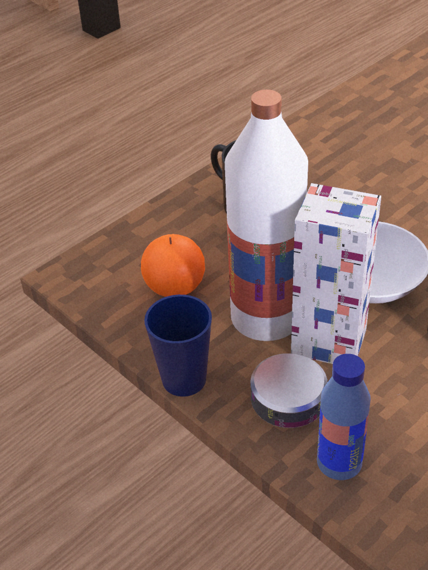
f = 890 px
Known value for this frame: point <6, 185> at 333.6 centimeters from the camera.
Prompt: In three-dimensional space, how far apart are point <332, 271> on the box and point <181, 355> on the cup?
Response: I get 24.4 centimeters.

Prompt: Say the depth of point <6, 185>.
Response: According to the information above, 333.6 centimeters.

